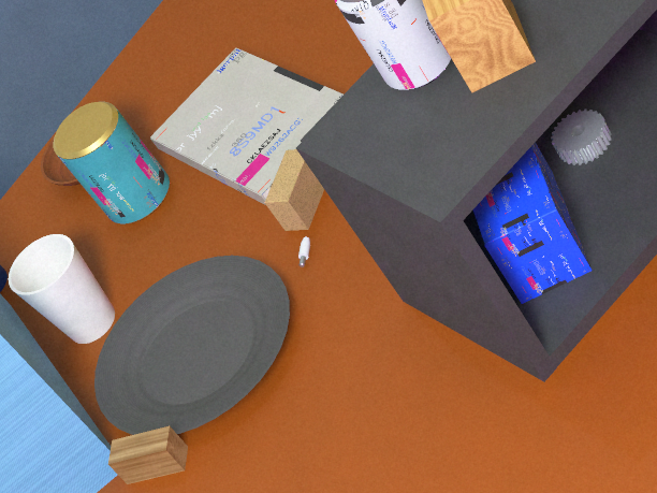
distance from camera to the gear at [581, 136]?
1.7 m from the camera.
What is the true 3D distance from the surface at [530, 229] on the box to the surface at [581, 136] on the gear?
Straight line: 0.16 m.
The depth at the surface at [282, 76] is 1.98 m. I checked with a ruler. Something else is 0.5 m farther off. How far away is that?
That would be 2.48 m.
